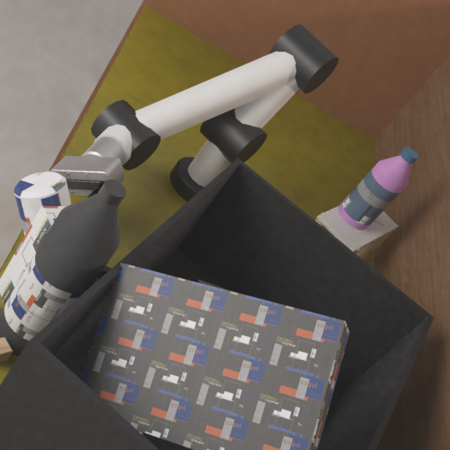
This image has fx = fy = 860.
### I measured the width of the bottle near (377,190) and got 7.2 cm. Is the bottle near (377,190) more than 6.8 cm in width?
Yes.

